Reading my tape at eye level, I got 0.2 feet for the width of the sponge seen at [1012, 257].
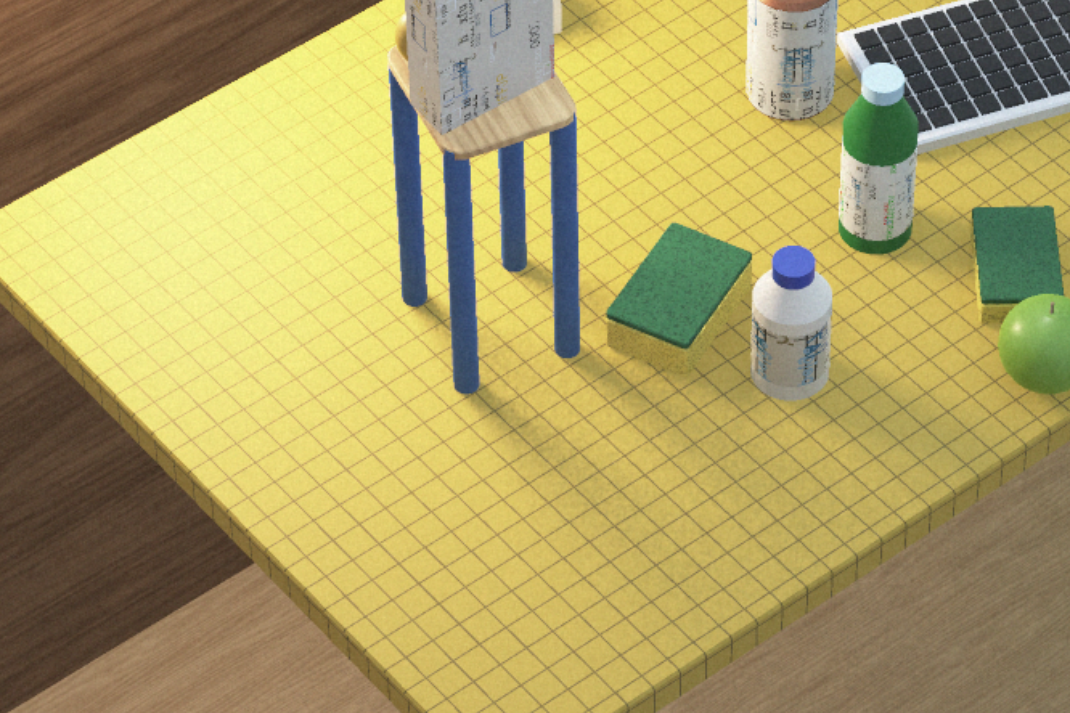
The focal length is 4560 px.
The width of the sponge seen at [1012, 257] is 0.2 feet.
